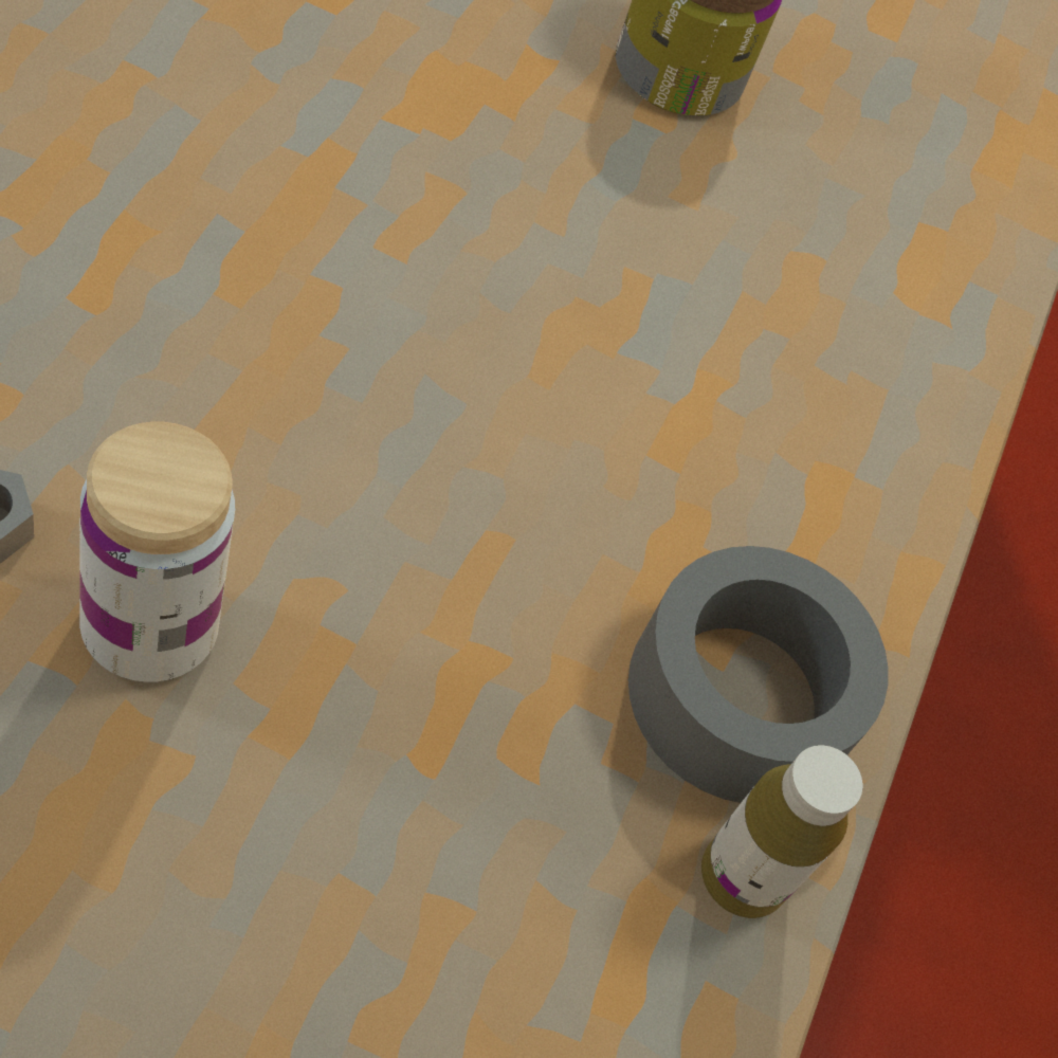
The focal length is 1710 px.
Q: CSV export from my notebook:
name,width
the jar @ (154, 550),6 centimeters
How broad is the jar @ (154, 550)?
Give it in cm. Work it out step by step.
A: Actual size = 6.0 cm (given)
Answer: 6.0 cm
